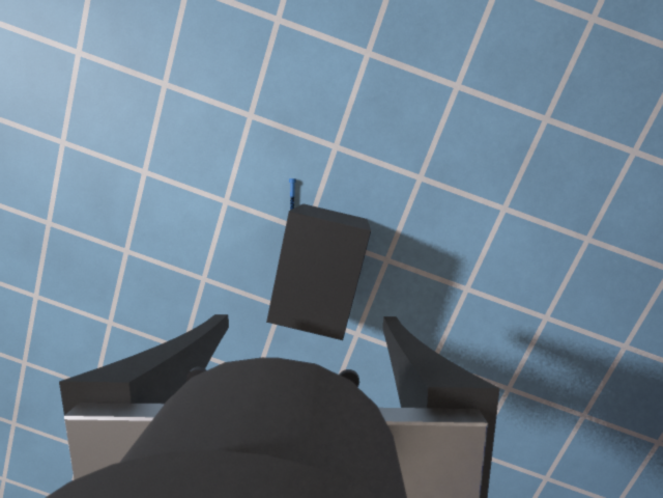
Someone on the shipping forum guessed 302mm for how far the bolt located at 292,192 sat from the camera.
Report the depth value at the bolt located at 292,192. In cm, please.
~22.8 centimeters
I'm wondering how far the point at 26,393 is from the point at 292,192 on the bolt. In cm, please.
~27.1 centimeters
